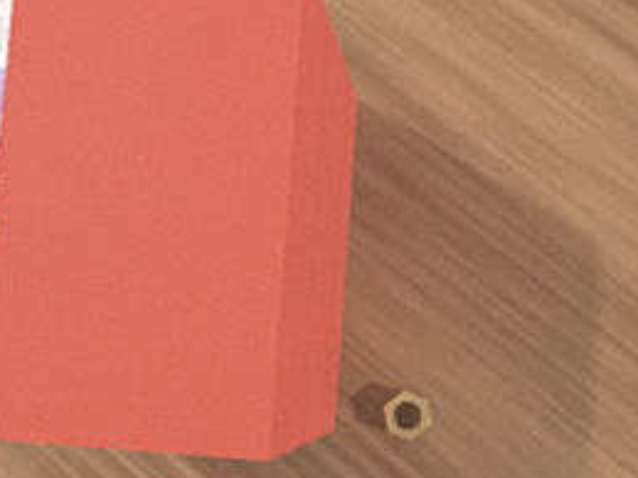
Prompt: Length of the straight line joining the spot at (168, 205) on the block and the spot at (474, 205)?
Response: Around 3.1 inches, point to point.

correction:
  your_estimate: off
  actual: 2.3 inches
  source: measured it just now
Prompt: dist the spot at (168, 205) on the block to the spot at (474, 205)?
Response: I'll go with the given 2.3 inches.

